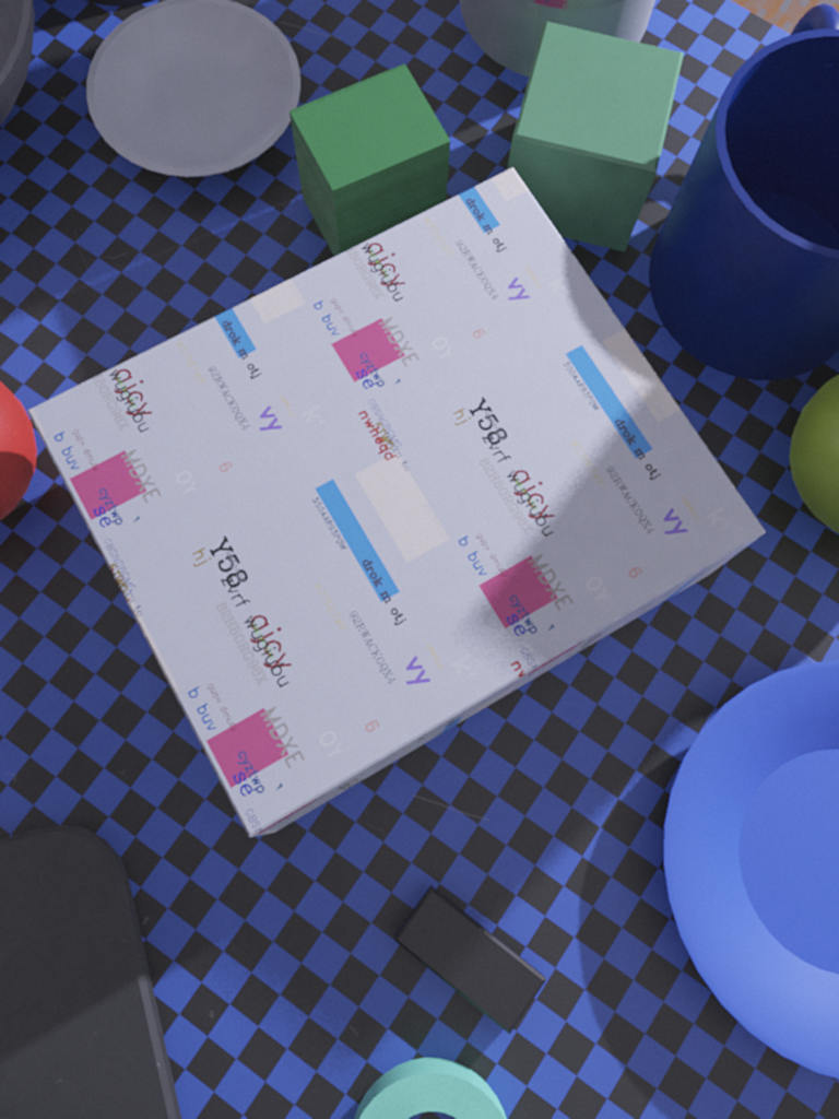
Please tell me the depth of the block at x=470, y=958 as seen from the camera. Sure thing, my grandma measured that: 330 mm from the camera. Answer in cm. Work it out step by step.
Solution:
Distance from the camera = 33.0 cm (as stated)
There's nothing to calculate: the depth is 33.0 cm.
